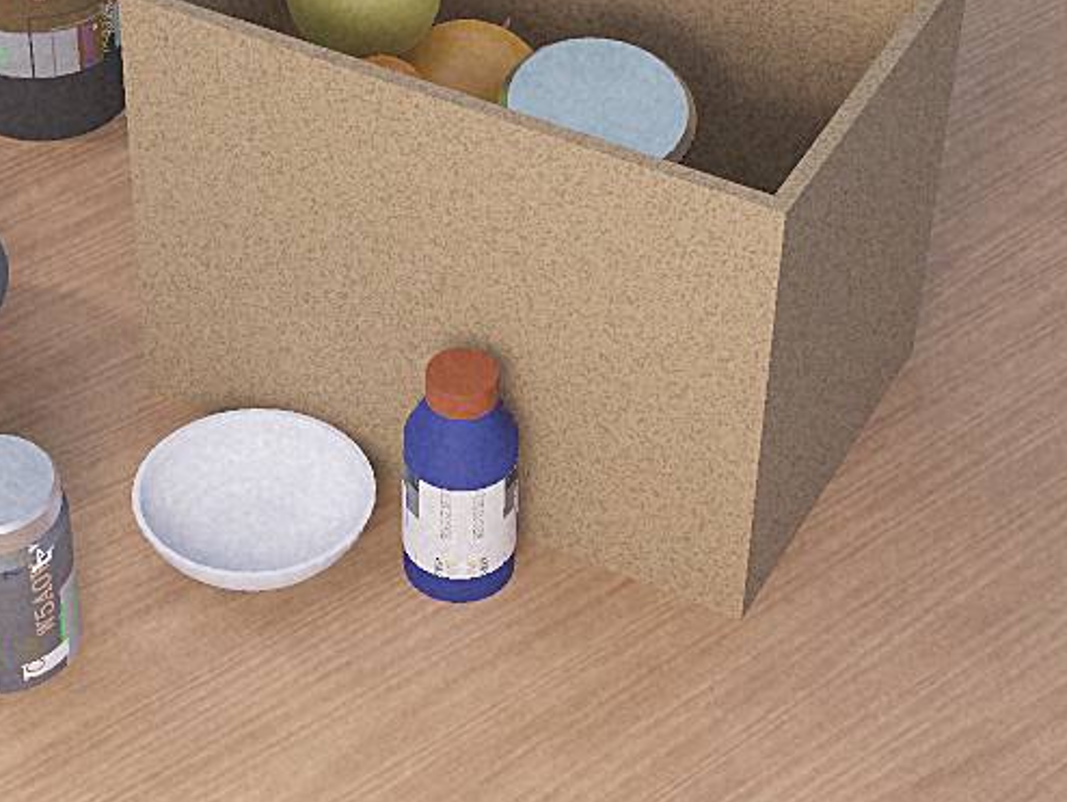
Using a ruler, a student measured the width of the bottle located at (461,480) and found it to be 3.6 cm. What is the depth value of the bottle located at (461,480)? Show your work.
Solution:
Real size = 3.6 cm (as stated)
Edge pixels: (404, 475), (517, 475)
Size in the image = 517 − 404 = 113 px
Focal length ≈ 2840 px
Depth = focal length × real size ÷ size in the image = 2840 × 3.6 ÷ 113 = 90.5 cm
